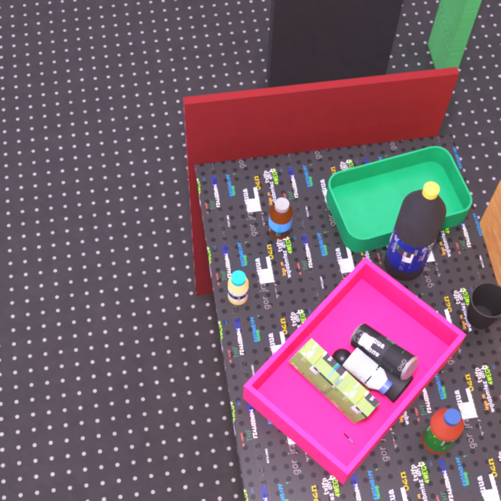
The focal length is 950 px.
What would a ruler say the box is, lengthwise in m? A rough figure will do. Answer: About 0.2 m
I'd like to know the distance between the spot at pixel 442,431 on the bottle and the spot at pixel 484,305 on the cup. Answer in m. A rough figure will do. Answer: About 0.4 m
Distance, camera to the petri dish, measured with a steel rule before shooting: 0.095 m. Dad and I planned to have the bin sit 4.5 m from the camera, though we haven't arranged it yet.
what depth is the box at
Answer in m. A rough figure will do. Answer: About 1.8 m
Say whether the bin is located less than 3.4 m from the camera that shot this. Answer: Yes
